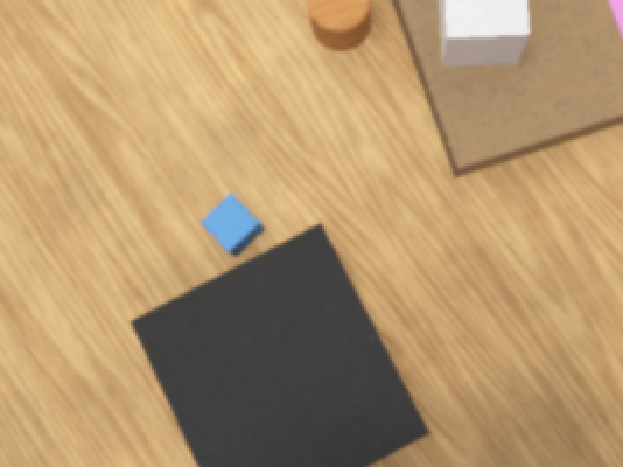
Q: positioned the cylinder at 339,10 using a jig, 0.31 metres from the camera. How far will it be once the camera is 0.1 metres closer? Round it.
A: That comes to 0.21 metres.
